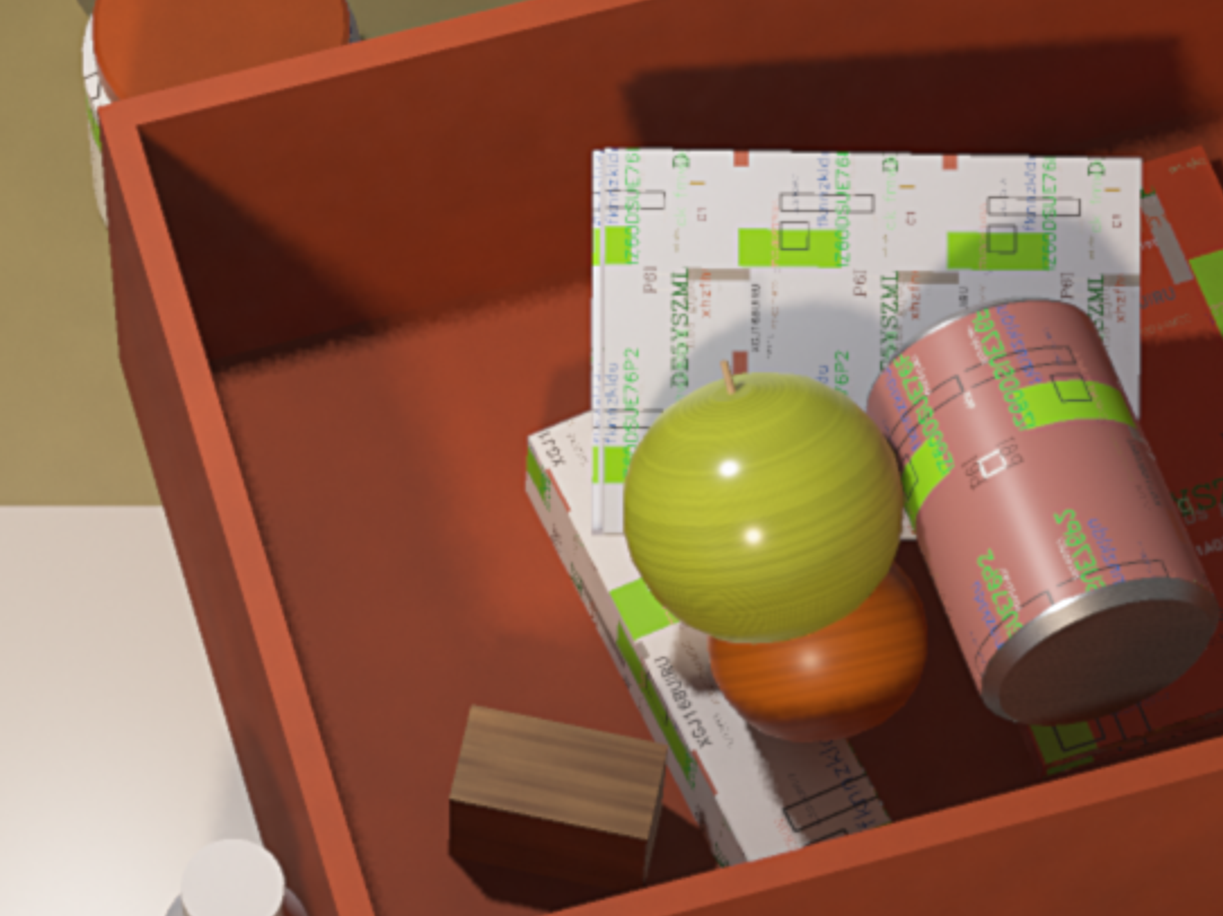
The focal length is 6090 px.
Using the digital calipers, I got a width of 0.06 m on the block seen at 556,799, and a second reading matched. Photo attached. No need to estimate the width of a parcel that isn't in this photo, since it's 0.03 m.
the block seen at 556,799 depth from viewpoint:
1.76 m
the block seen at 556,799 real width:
0.06 m
